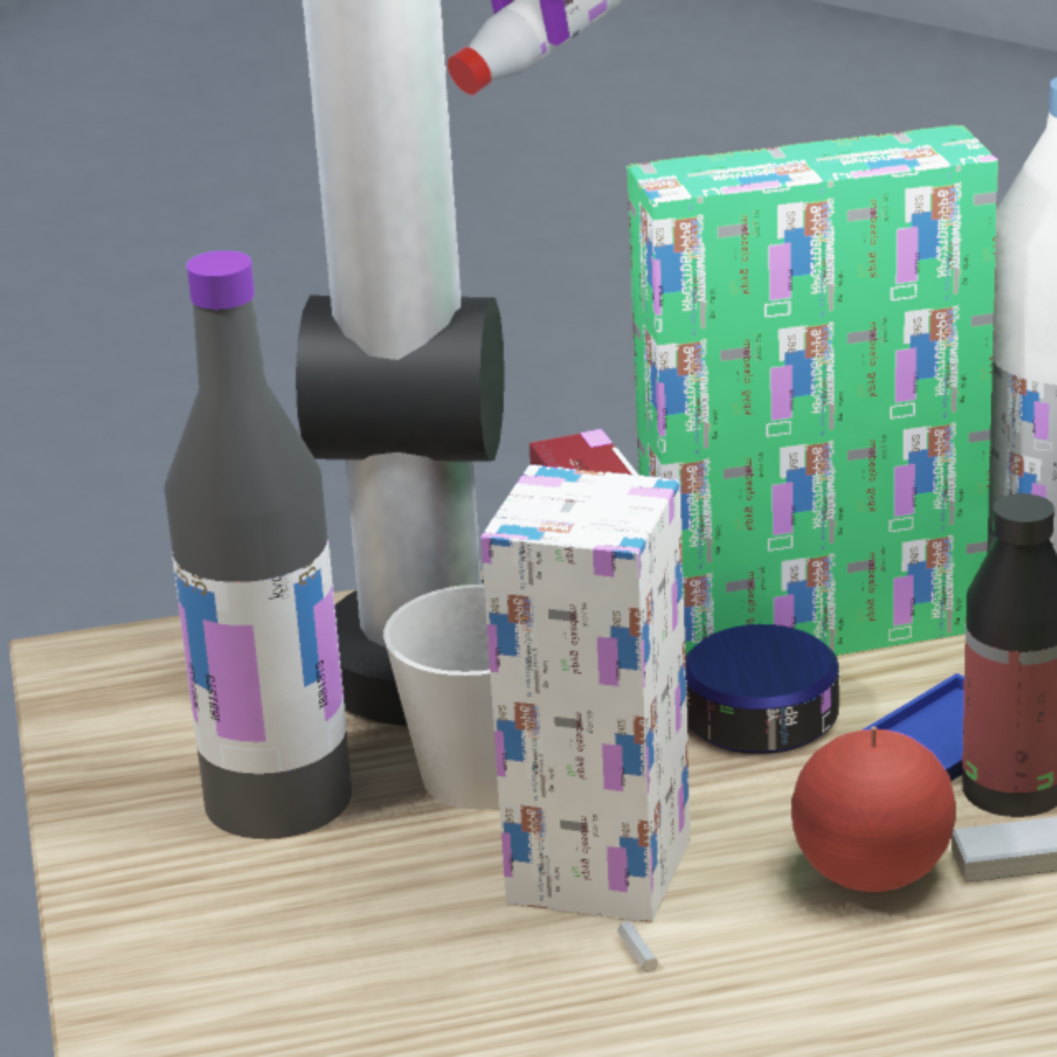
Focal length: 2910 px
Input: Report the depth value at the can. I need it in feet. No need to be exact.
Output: Approx. 5ft.
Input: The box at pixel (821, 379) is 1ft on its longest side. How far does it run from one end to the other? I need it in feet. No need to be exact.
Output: 1ft.
